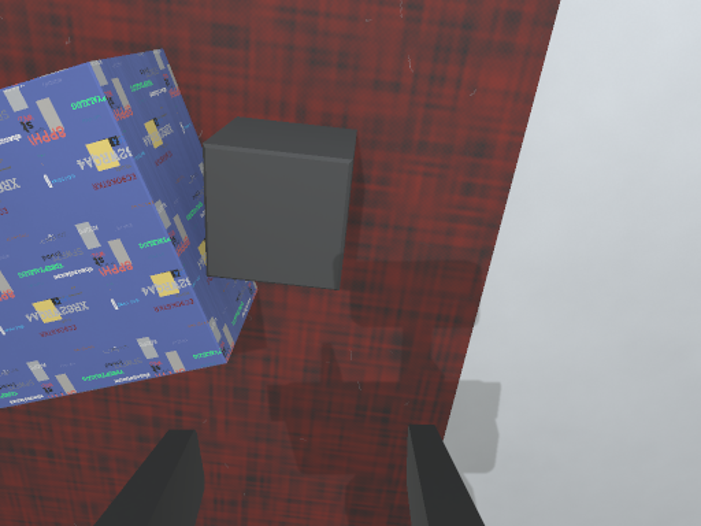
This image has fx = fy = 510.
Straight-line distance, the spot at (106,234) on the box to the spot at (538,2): 20.4cm.
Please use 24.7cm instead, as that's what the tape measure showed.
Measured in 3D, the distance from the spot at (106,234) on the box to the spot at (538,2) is 24.7cm.
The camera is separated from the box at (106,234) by 24.2cm.
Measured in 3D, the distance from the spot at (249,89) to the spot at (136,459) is 31.9cm.
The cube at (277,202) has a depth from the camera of 24.5cm.
